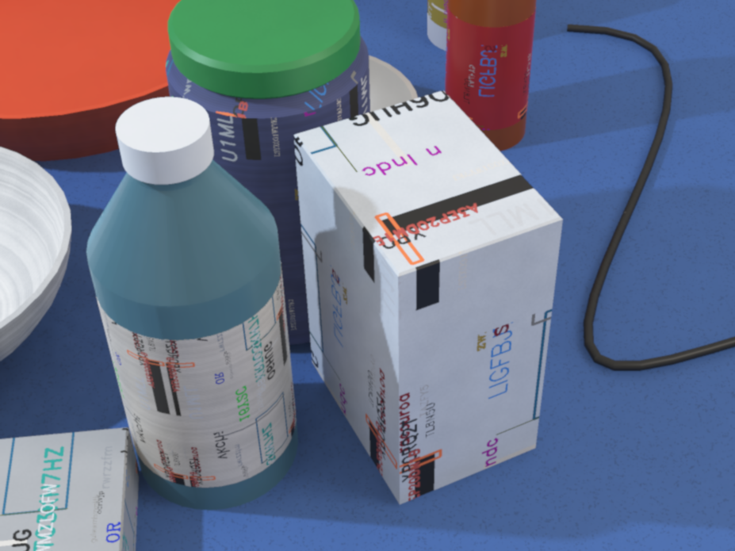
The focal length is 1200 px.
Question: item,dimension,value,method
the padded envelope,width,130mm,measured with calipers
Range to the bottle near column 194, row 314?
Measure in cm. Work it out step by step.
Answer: Real size ≈ 6.5 cm
Endpoints: (103, 324), (282, 281)
Size in pixels = √((282 − 103)² + (324 − 281)²) = 184 px
Depth = focal length × real size ÷ size in pixels = 1200 × 6.5 ÷ 184 = 42.4 cm
